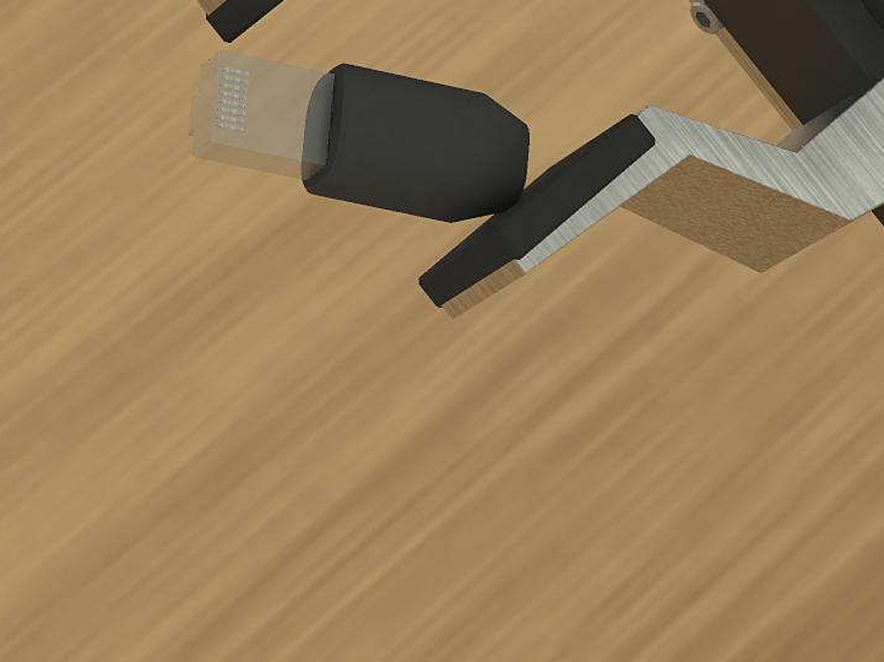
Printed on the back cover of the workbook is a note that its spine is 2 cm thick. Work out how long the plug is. 4.1 cm
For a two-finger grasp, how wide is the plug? 1.6 cm
